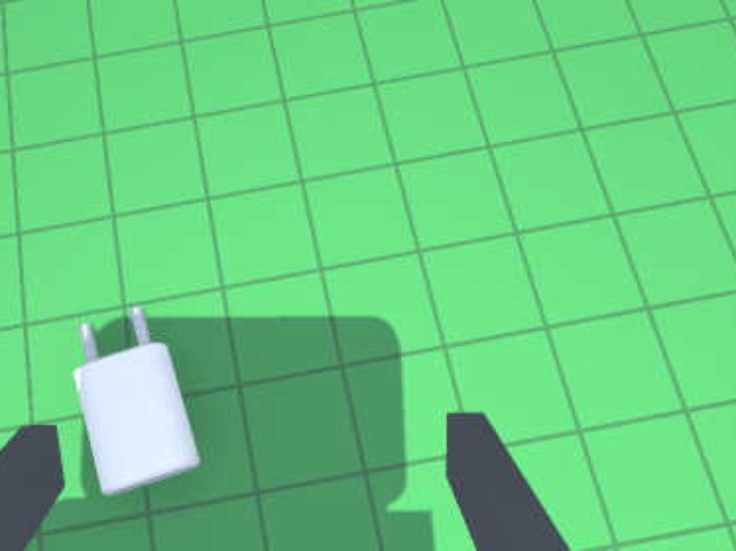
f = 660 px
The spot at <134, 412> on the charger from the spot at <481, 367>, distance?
12.1cm
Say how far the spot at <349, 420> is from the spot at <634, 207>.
13.5cm
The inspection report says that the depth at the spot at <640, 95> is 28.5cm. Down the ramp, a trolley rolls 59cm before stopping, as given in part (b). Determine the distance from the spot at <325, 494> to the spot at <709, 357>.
14.3cm
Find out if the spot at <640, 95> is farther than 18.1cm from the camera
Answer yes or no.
yes
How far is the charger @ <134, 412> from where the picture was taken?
20.9cm
